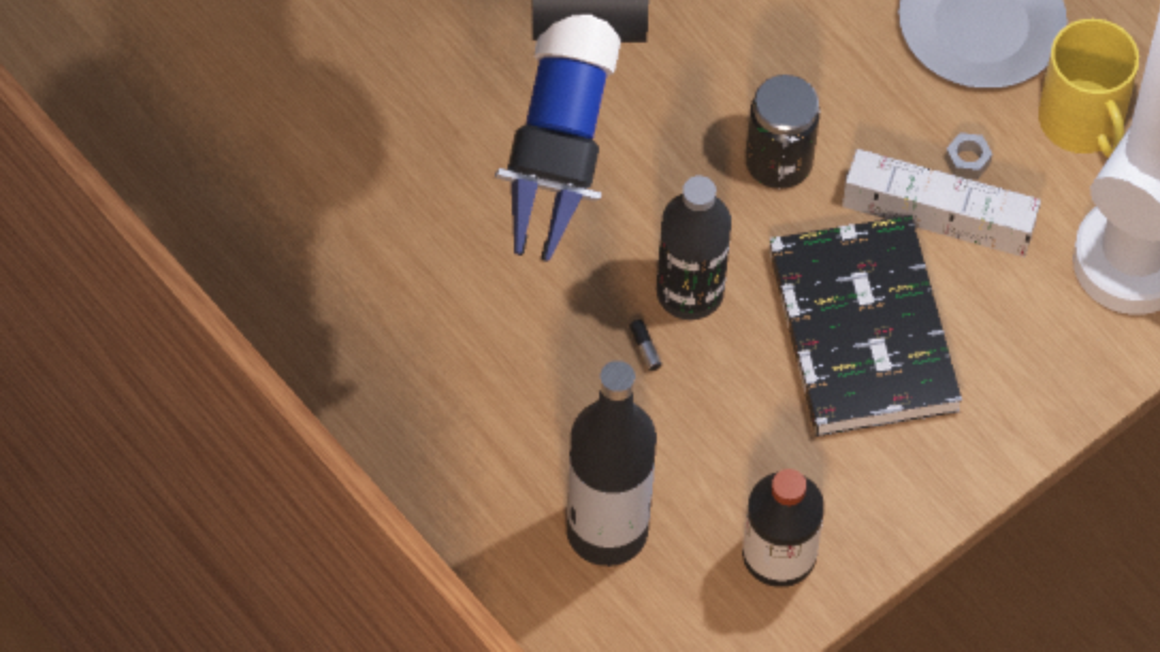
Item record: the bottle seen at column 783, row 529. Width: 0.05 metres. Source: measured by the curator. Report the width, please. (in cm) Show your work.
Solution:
Real size = 5.0 cm (as stated)
So the width is 5.0 cm.
